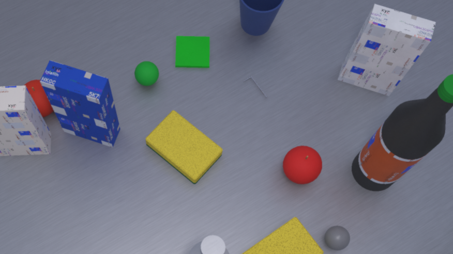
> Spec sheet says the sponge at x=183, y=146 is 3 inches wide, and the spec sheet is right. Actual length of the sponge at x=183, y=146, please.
approx. 4.5 inches
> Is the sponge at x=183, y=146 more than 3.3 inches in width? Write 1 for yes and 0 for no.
0
